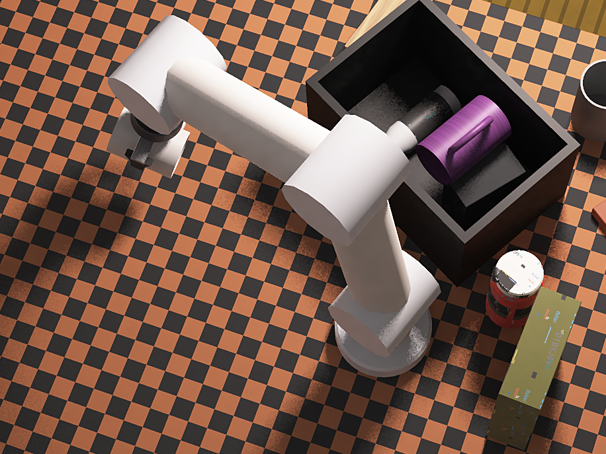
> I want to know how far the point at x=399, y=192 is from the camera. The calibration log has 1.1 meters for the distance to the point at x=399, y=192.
1.1 meters
